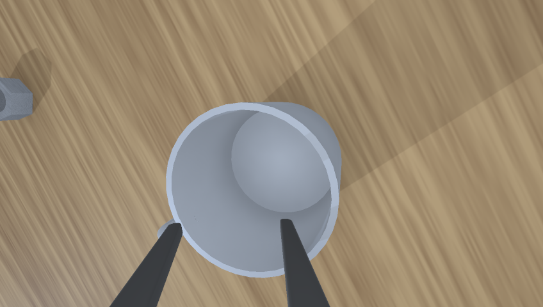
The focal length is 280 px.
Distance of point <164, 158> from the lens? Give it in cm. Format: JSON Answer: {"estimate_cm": 22.3}
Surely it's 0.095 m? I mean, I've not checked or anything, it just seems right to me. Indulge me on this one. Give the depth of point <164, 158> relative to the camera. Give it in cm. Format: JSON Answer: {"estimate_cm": 22.3}
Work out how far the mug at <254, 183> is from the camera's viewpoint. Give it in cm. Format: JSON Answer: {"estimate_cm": 20.3}
